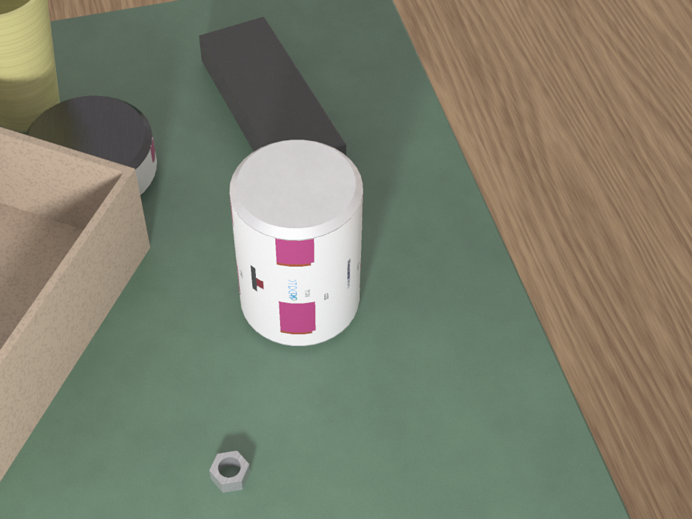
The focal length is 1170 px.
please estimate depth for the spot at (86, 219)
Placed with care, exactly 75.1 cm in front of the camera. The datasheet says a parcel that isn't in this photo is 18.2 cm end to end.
75.1 cm

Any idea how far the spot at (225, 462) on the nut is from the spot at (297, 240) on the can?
about 13.4 cm

